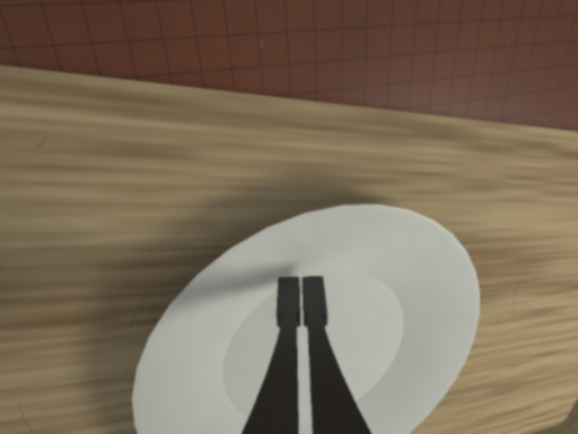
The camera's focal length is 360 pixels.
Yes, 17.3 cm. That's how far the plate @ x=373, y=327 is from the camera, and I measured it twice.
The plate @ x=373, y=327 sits 17.3 cm from the camera.
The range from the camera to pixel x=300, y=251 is 13.4 cm.
